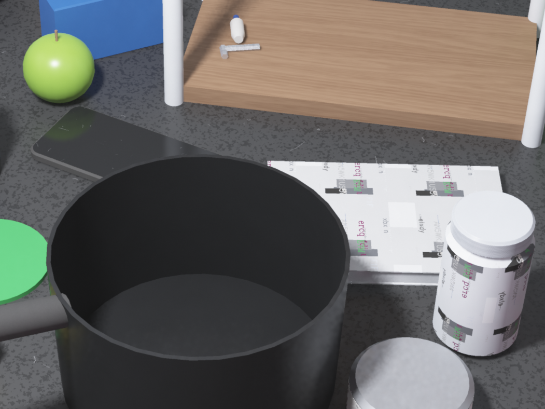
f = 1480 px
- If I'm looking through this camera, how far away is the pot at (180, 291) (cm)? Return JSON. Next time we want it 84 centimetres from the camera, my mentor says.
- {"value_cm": 109.8}
